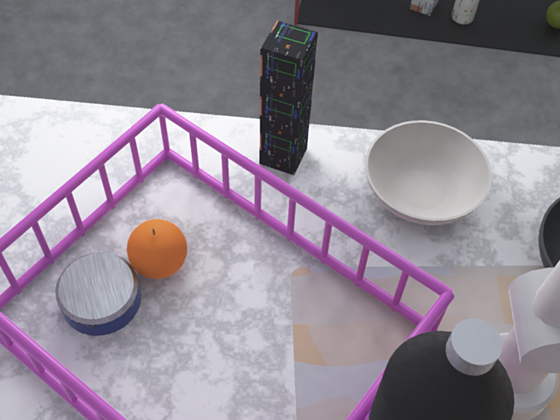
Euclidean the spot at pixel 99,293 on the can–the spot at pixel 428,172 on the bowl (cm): 40.8
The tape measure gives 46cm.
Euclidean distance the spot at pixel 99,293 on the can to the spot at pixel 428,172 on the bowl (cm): 46
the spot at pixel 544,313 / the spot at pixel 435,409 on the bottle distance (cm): 20.5
